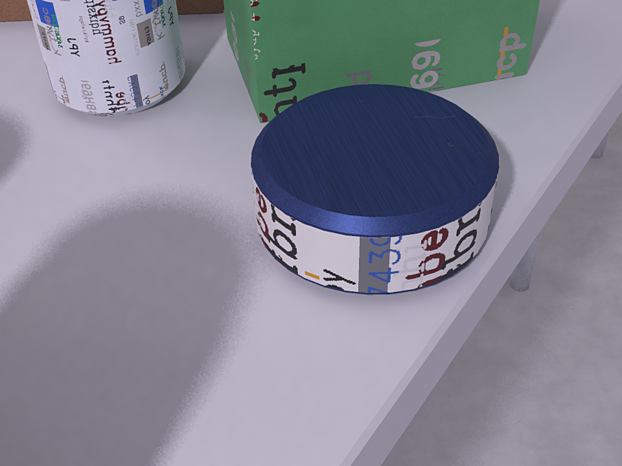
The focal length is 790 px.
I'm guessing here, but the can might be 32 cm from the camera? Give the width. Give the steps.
Distance from the camera ≈ 26.3 cm
Edge pixels: (253, 189), (495, 189)
Span in pixels = 495 - 253 = 242 px
True span = distance from the camera * span in pixels / focal length = 26.3 * 242 / 790 = 8.1 cm
